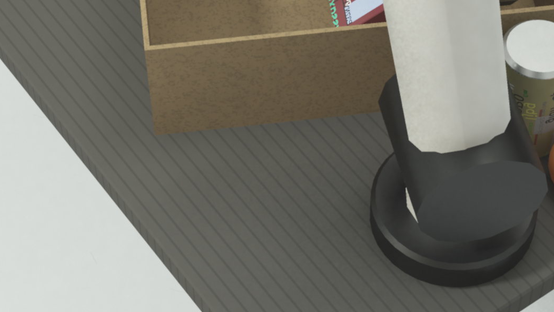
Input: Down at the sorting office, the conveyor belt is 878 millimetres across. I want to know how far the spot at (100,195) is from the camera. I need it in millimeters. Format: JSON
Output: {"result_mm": 2381}
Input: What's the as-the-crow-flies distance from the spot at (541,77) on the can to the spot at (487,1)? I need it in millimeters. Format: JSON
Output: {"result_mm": 233}
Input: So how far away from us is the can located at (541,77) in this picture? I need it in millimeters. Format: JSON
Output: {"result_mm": 1371}
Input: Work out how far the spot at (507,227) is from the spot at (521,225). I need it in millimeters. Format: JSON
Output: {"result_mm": 40}
